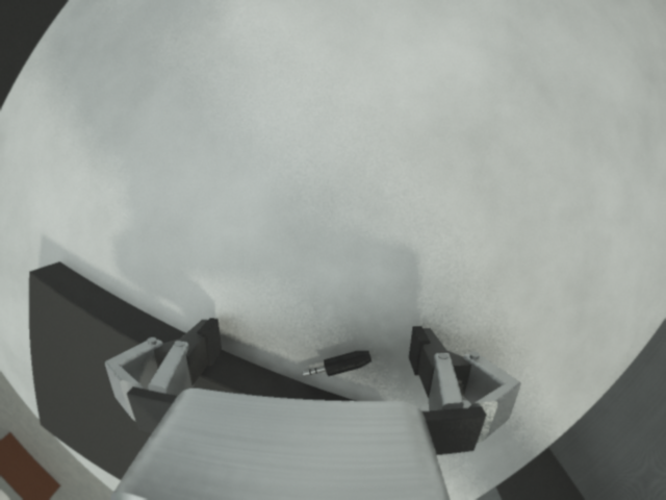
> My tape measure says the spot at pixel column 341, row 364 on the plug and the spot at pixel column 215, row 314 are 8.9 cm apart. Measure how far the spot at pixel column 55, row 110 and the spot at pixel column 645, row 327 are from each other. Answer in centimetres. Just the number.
55.1
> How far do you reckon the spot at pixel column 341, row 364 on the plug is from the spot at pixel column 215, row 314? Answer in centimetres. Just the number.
8.9
